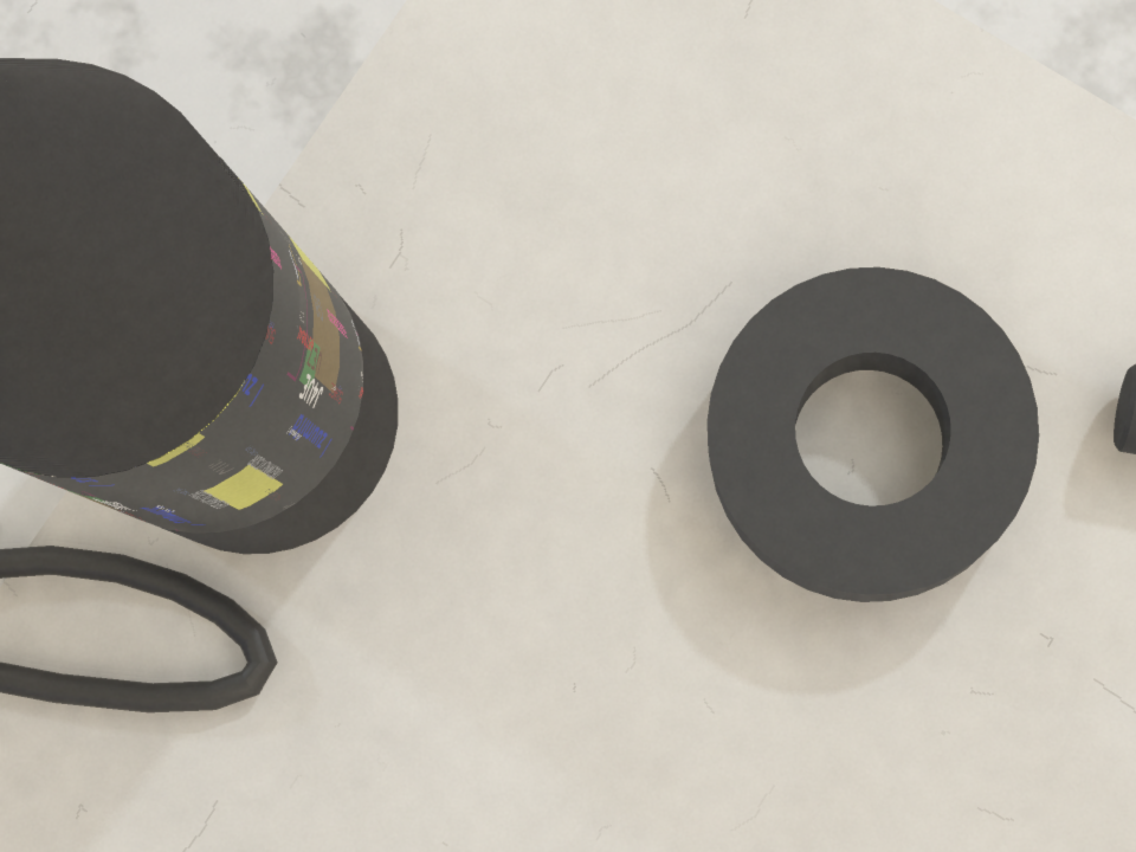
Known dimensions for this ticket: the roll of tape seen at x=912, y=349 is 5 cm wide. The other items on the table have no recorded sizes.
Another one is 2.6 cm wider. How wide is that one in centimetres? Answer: 7.6 cm
